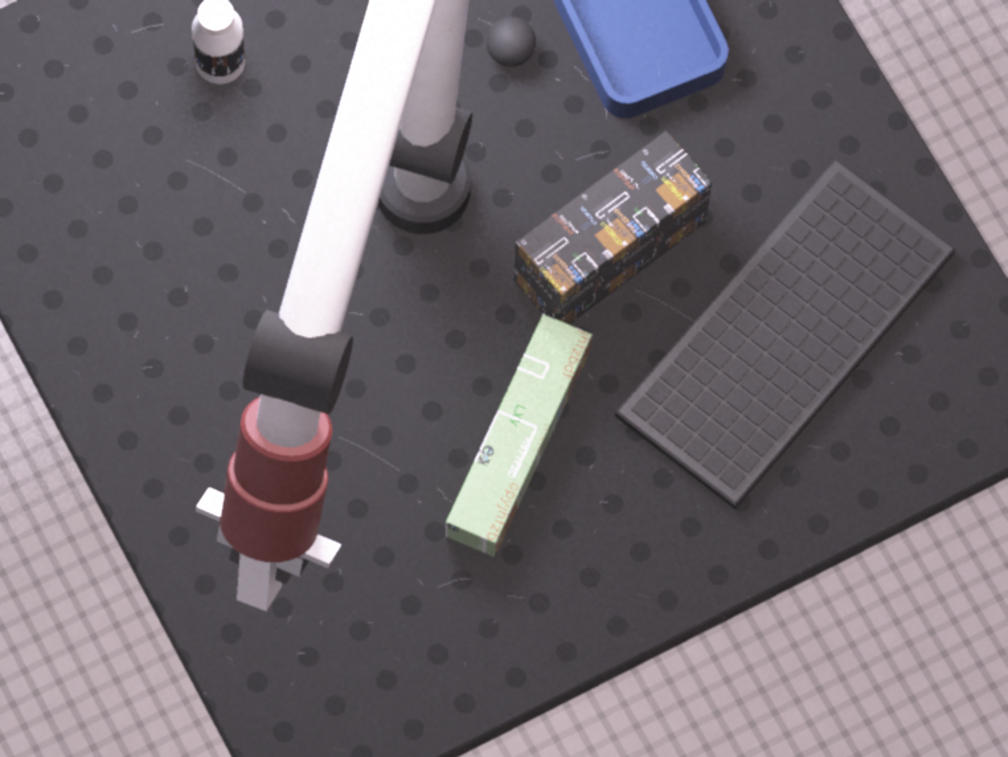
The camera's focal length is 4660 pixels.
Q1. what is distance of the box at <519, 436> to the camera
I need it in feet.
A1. 12.8 ft

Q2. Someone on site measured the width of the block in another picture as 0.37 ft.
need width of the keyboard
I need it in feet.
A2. 0.4 ft

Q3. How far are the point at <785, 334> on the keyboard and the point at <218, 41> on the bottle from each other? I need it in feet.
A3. 1.8 ft

